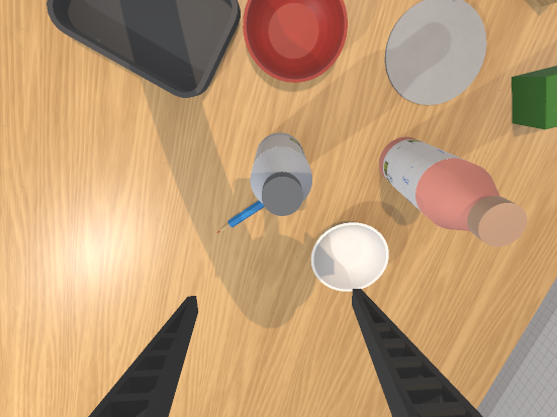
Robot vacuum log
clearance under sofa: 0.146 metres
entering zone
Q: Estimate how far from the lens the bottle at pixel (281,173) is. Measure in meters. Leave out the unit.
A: 0.247
